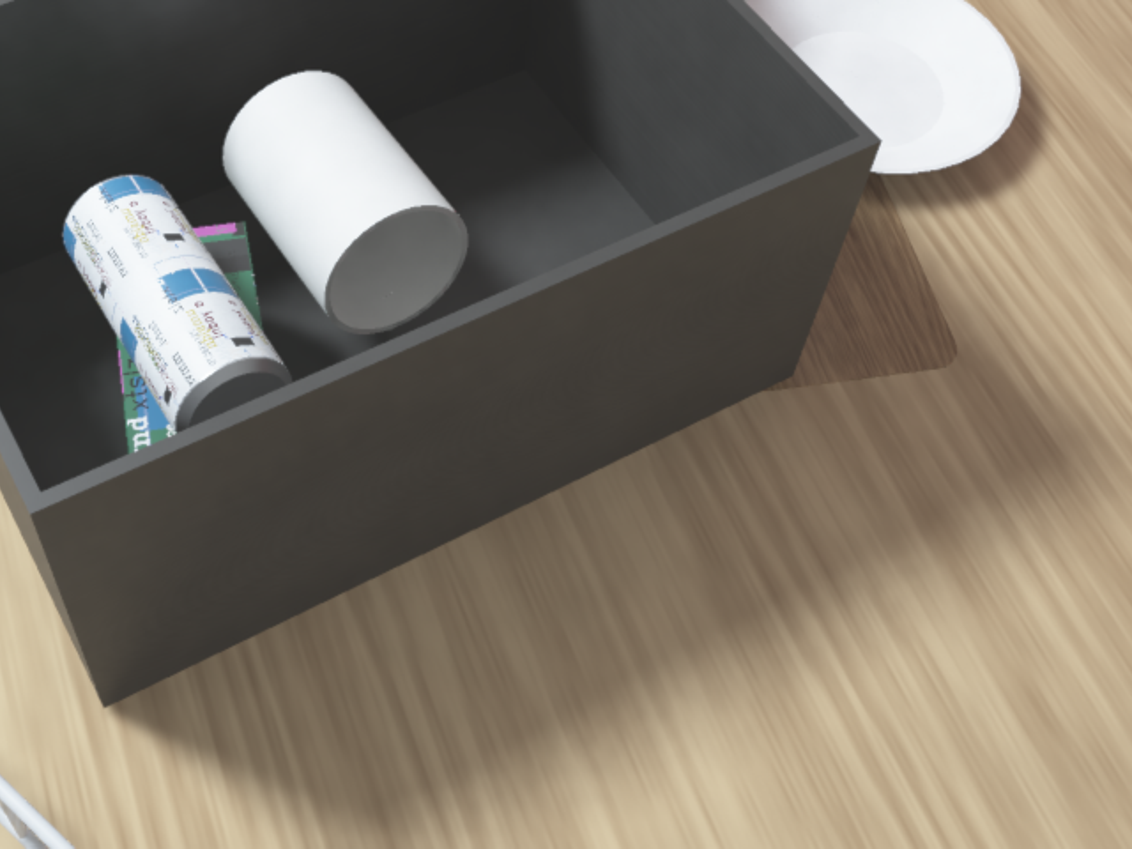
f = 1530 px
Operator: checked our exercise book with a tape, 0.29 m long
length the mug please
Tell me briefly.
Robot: The longest visible dimension of the mug is 0.13 m.
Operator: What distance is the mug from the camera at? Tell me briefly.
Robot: The camera is separated from the mug by 0.696 m.
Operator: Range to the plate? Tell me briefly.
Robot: The camera sees the plate at a depth of 0.904 m.
